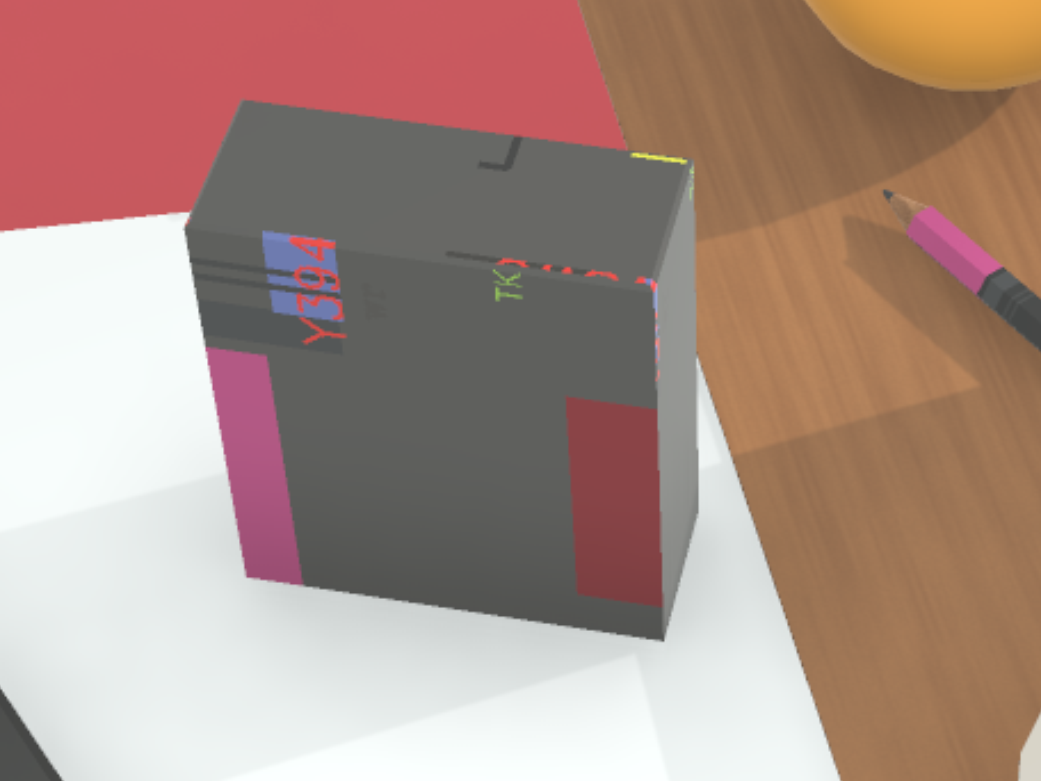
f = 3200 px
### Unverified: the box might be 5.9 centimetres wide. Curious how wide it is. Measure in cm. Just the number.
7.7

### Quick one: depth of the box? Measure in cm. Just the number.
48

